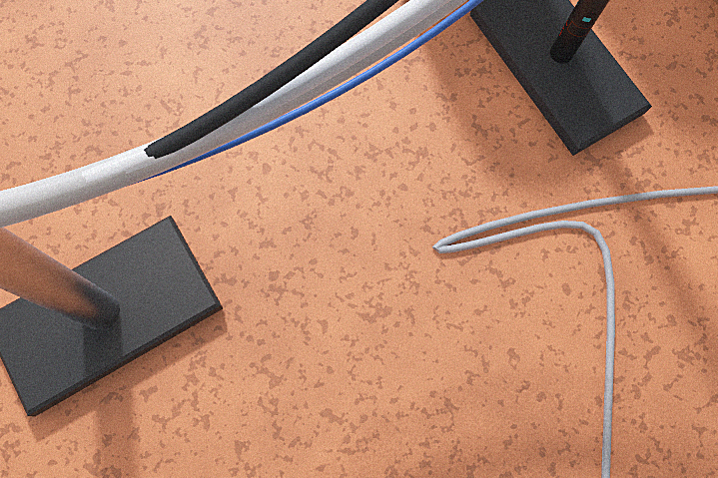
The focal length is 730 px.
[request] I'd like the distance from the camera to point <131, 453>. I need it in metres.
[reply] 0.397 m.
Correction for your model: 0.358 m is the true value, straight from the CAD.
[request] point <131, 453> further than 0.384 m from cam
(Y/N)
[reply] N.
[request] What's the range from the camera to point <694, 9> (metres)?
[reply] 0.435 m.
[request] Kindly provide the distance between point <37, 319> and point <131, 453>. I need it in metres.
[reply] 0.082 m.
